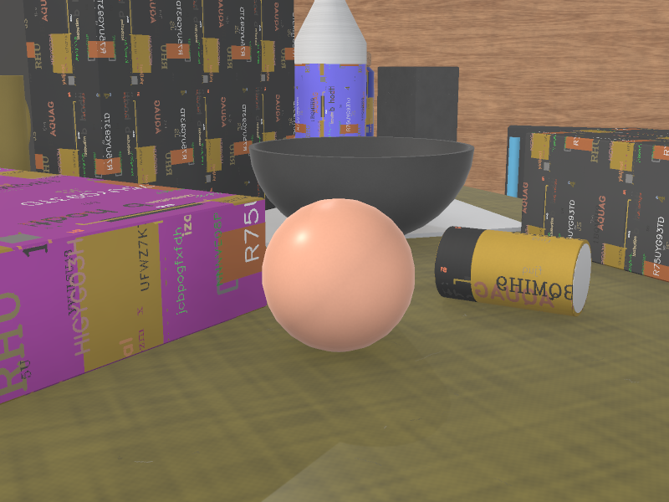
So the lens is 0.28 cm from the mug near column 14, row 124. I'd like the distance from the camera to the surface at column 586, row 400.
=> About 26.6 cm from the camera.
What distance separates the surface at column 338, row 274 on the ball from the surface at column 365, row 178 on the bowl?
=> That's roughly 17.7 cm.
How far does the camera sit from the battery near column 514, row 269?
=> 35 cm or so.
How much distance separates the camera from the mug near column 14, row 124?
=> 0.28 cm can't be right. It looks like about 70.8 cm.
